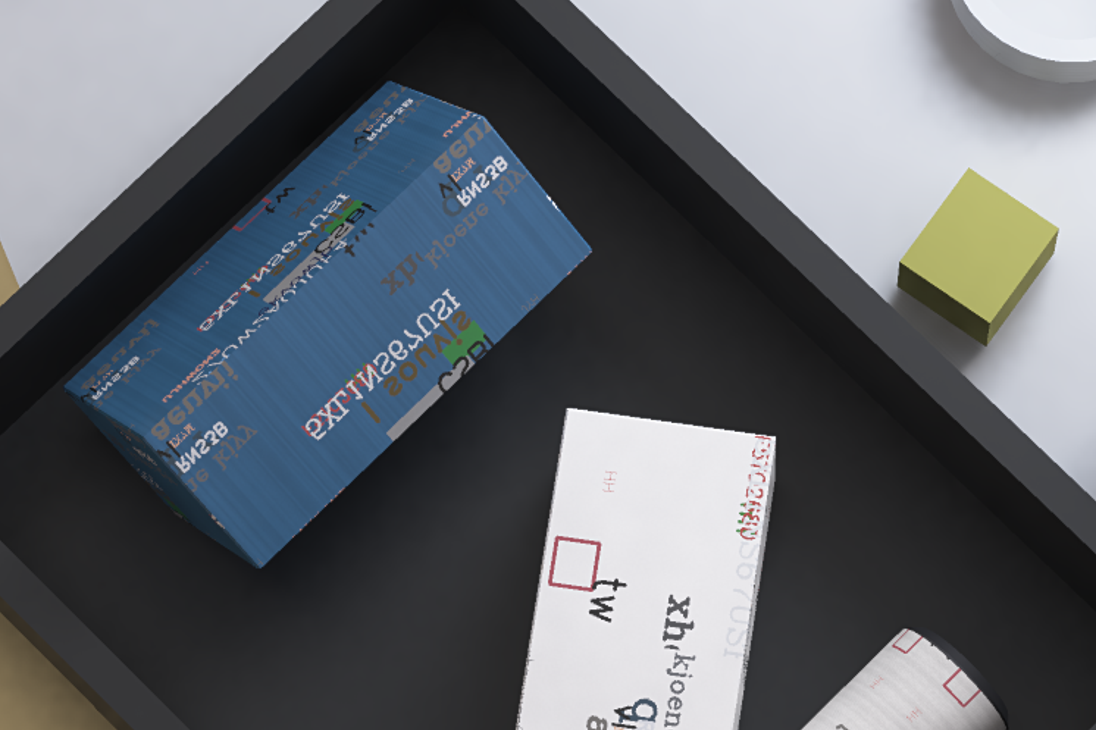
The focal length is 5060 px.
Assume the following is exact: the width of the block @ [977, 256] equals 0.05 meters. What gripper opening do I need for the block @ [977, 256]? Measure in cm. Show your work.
Physical span ≈ 5.0 cm (your figure)
So the width is 5.0 cm.
